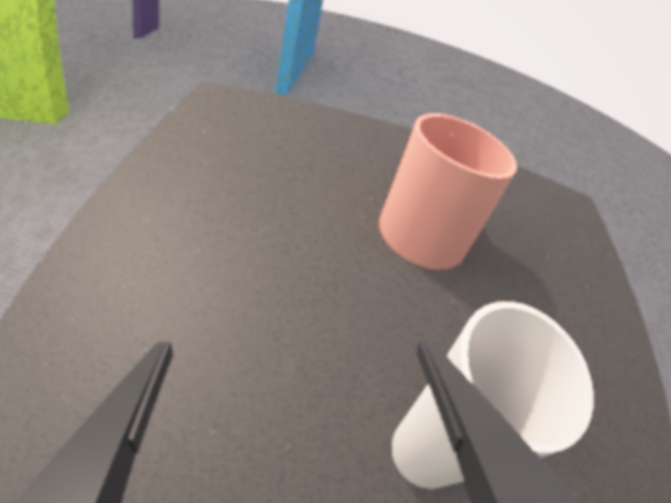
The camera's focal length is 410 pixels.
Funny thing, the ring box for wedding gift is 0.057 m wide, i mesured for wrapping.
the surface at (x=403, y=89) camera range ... 2.601 m.
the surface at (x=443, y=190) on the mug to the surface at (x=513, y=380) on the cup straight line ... 0.15 m.
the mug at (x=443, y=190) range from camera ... 0.3 m.
